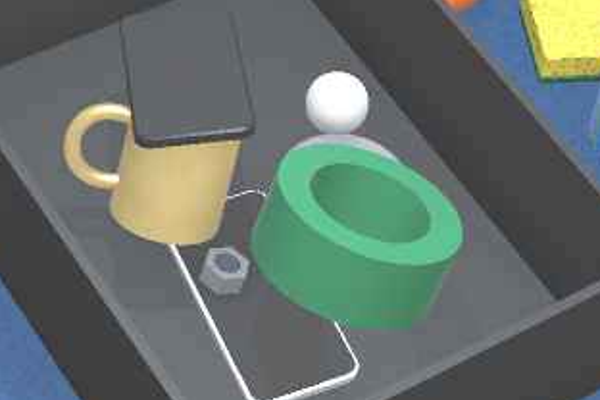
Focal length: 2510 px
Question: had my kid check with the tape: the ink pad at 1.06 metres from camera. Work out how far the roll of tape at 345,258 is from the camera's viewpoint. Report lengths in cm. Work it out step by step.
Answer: Physical size ≈ 11.3 cm
Endpoints: (265, 196), (444, 277)
Size in pixels = √((444 - 265)² + (277 - 196)²) = 196 px
Distance from the camera = focal length · physical size / size in pixels = 2510 · 11.3 / 196 = 144.7 cm
